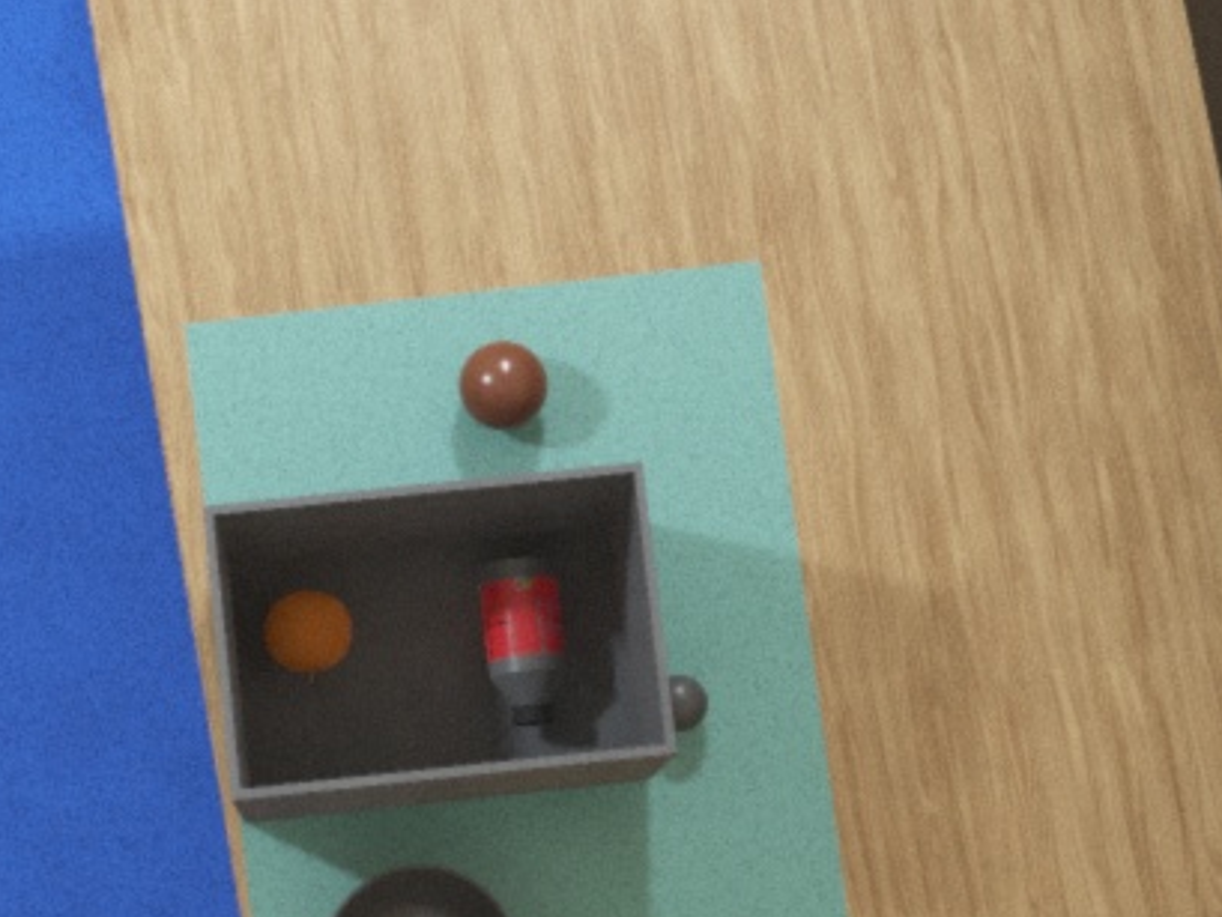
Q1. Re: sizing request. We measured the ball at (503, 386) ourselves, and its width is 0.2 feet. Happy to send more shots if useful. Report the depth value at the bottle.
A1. Around 7.2 feet.

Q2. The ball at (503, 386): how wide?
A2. 0.2 feet.

